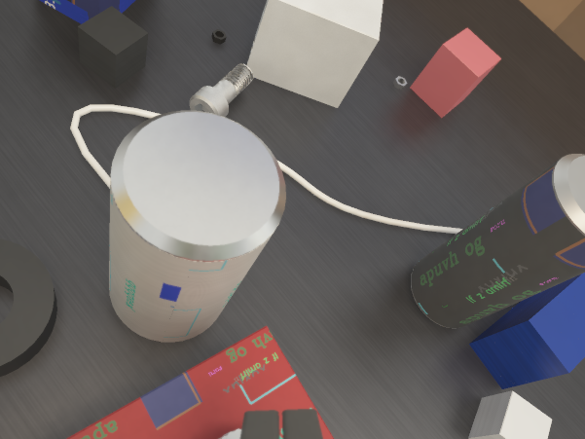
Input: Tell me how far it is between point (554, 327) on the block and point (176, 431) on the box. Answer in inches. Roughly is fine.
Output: ~9in
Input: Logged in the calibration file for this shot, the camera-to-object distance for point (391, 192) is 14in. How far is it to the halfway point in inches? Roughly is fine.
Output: 7in
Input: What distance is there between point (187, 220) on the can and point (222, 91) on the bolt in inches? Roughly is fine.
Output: ~7in
